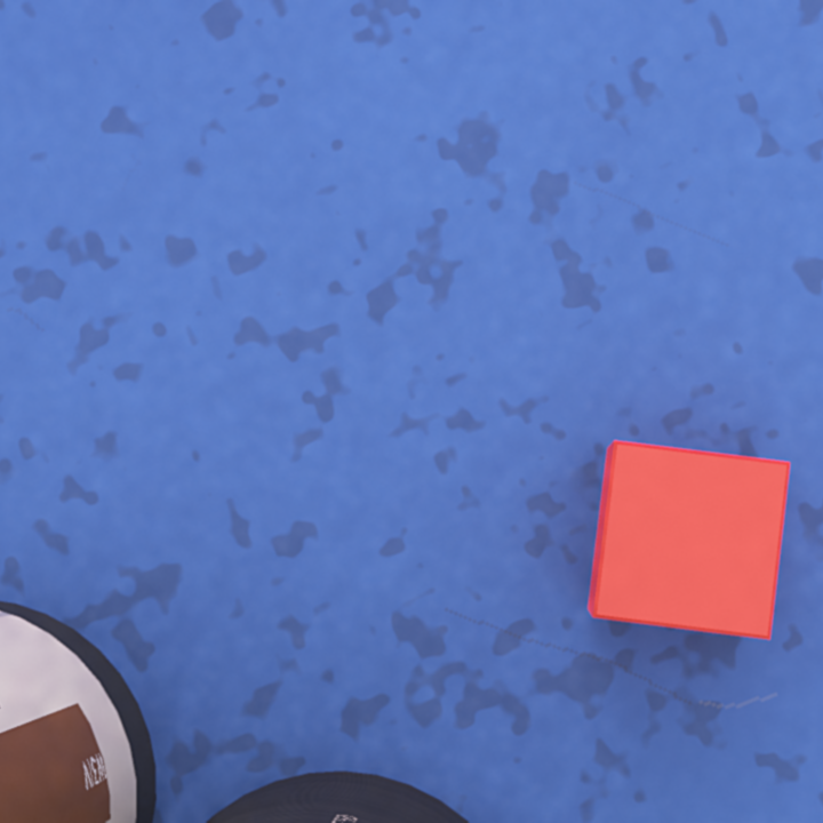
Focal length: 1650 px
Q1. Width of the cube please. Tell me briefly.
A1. Close to 3 centimeters.

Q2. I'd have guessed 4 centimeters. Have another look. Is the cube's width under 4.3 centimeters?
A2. Yes

